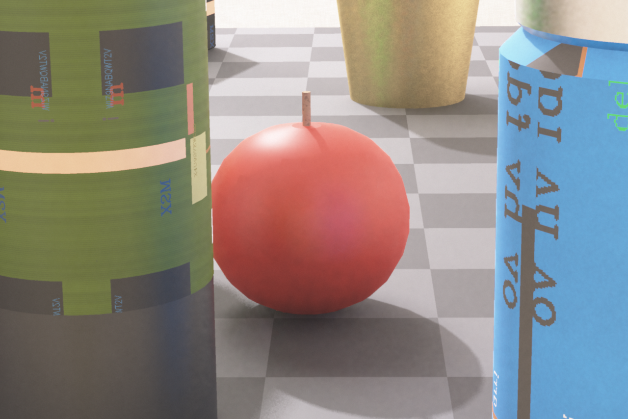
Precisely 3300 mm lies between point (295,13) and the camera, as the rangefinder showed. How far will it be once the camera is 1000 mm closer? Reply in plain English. Going by the figure you gave, it's 2300 mm.
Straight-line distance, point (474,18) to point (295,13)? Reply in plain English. Straight line: 2527 mm.
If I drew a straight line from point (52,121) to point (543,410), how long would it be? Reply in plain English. It comes to 124 mm.
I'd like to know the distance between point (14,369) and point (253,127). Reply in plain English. I get 382 mm.
